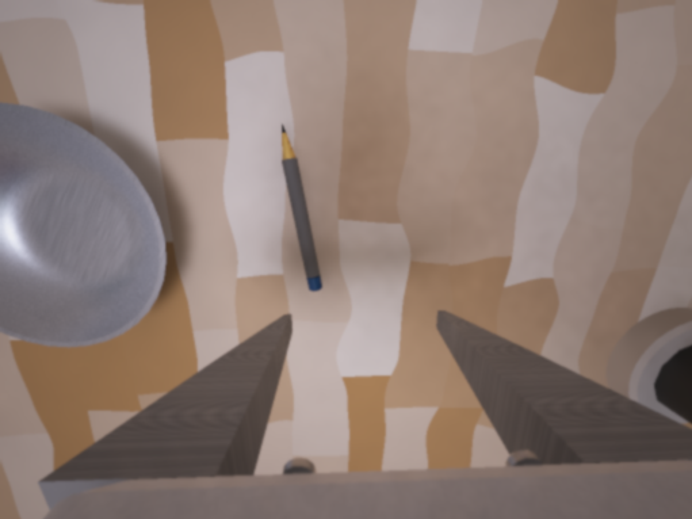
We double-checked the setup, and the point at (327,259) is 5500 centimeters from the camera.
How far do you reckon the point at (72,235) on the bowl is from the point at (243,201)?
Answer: 10.5 centimeters
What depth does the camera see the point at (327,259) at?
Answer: I think there's been a mix-up: it looks like 18 centimeters, not 5500 centimeters.
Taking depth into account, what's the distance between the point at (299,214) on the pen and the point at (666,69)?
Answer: 23.3 centimeters
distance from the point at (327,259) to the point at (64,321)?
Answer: 16.2 centimeters
